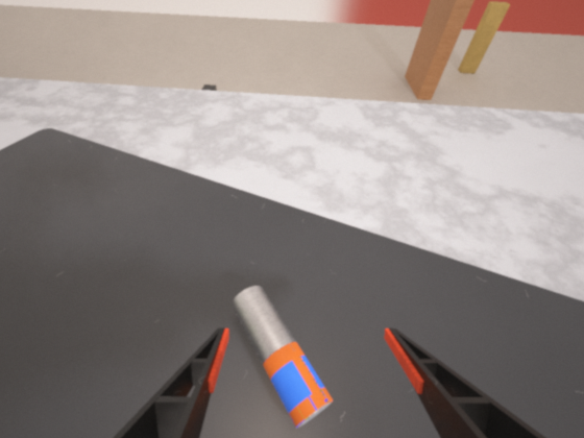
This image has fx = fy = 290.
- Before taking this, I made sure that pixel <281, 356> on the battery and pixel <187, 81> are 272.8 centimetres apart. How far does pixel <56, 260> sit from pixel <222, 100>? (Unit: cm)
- 27.1 centimeters
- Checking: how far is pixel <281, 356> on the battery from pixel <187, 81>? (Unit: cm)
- 272.8 centimeters
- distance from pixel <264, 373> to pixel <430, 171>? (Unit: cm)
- 24.6 centimeters
